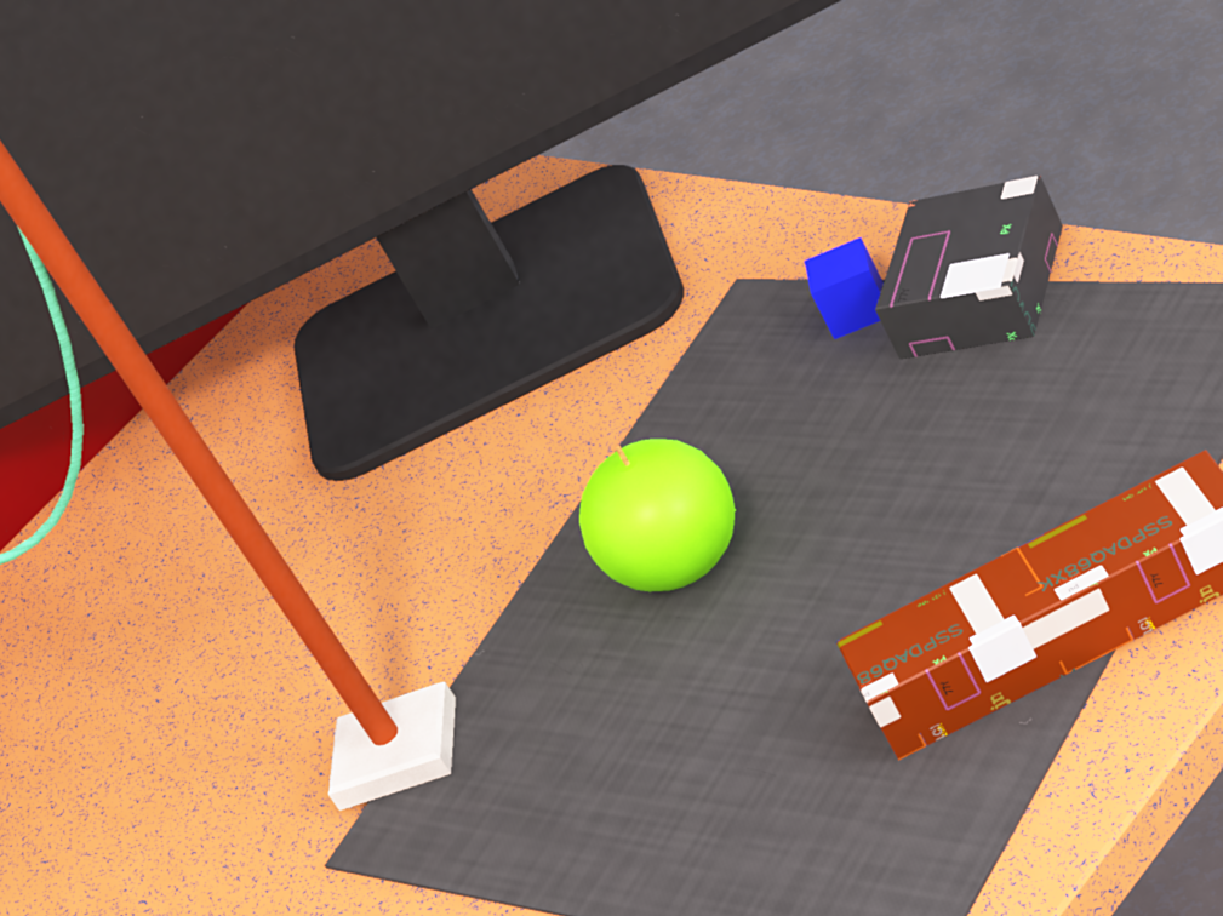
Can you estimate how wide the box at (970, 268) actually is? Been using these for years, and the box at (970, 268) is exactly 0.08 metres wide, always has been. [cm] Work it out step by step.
Physical size = 8.0 cm (your figure)
No estimate is needed, so the answer is 8.0 cm.
